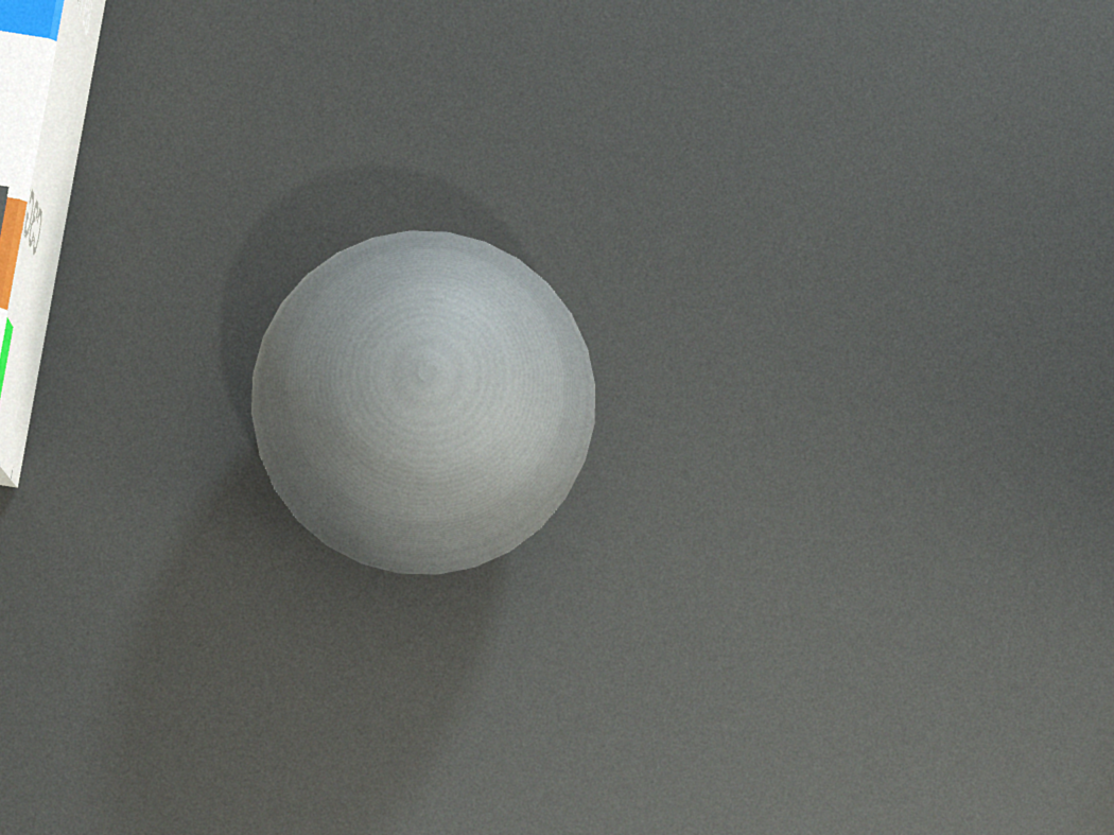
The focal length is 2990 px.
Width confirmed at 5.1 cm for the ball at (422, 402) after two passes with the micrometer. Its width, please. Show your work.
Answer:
True size ≈ 5.1 cm (your figure)
So the width is 5.1 cm.
